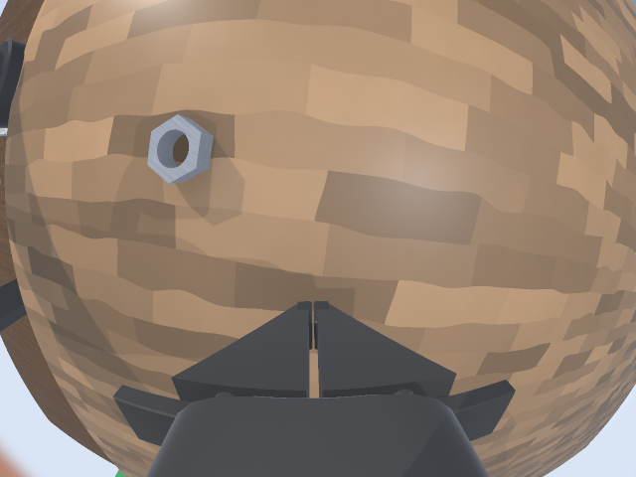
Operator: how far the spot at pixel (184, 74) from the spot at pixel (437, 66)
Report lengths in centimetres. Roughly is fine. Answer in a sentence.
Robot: The spot at pixel (184, 74) and the spot at pixel (437, 66) are 12 centimetres apart.
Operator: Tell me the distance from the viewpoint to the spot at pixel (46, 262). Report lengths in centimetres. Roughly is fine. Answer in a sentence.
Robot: The camera sees the spot at pixel (46, 262) at a depth of 12 centimetres.
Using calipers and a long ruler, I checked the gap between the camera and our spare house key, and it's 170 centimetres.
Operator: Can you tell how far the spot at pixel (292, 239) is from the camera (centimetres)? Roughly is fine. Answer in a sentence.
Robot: The camera is separated from the spot at pixel (292, 239) by 11 centimetres.
